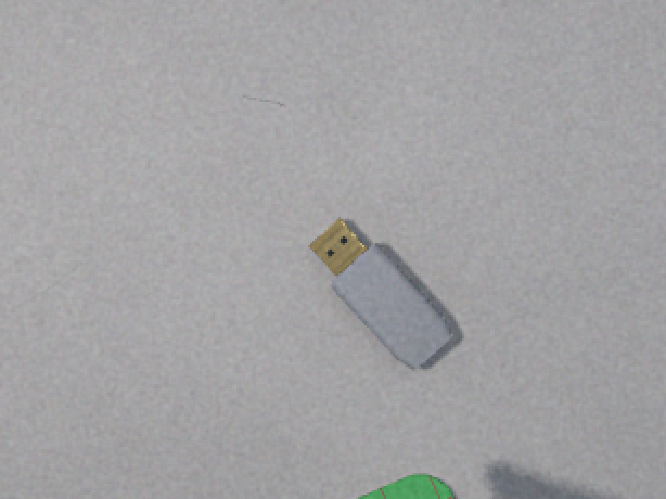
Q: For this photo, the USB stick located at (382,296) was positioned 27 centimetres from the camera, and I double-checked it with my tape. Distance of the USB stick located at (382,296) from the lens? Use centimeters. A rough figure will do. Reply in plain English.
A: The USB stick located at (382,296) sits 27 centimetres from the camera.
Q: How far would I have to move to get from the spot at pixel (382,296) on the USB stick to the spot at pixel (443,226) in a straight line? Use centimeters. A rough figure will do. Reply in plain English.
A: From the spot at pixel (382,296) on the USB stick to the spot at pixel (443,226) it is 3 centimetres.
